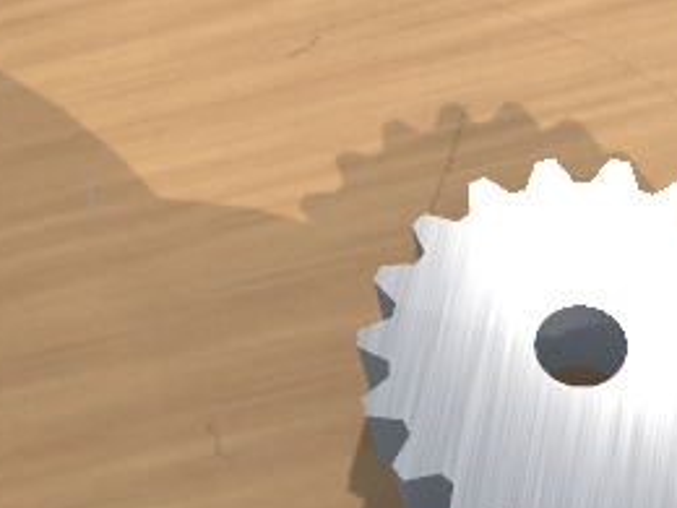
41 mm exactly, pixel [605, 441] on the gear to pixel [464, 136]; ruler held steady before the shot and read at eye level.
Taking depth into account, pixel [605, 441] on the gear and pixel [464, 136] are 41 mm apart.
